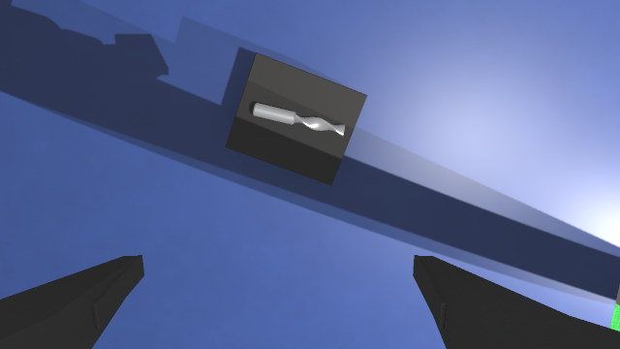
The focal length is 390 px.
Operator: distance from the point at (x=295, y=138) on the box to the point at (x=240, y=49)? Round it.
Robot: 12 cm
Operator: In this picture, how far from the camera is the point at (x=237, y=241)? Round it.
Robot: 47 cm
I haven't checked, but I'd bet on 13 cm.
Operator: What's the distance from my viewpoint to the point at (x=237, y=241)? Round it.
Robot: 47 cm
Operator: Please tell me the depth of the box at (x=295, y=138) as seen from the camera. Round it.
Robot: 39 cm
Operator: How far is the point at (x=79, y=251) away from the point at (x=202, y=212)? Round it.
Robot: 16 cm
